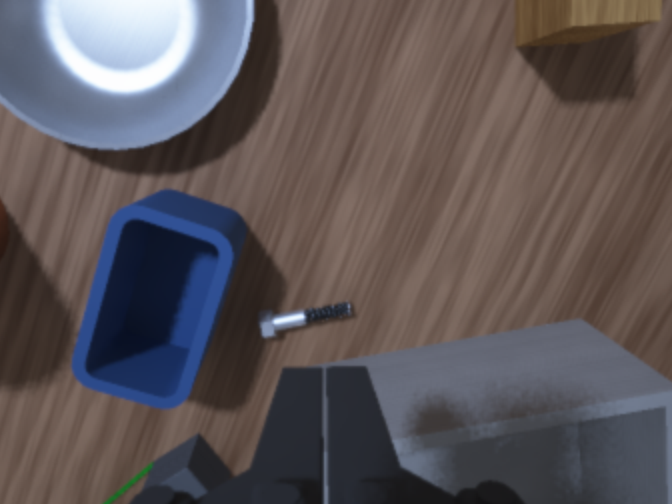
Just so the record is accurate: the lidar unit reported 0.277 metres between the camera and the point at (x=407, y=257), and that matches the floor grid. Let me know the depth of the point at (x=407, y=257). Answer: That's 0.277 metres.
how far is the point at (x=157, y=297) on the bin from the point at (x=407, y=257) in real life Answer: It comes to 0.137 metres.
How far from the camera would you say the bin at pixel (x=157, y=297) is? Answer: The depth is 0.271 metres.
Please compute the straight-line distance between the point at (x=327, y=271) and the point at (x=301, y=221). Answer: Straight line: 0.031 metres.
